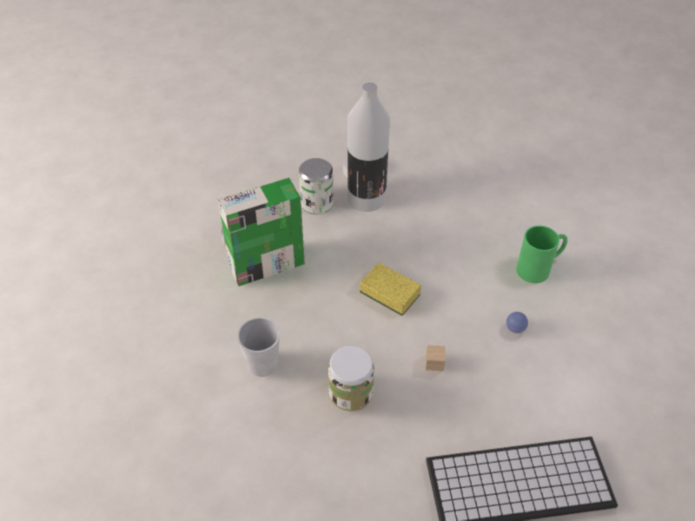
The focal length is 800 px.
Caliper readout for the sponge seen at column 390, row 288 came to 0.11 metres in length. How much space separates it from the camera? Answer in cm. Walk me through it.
True span = 11.0 cm, as given
Edge pixels: (366, 275), (413, 301)
Span in the image = √((413 - 366)² + (301 - 275)²) = 54 px
Depth = focal length · true span / span in the image = 800 · 11.0 / 54 = 163.0 cm
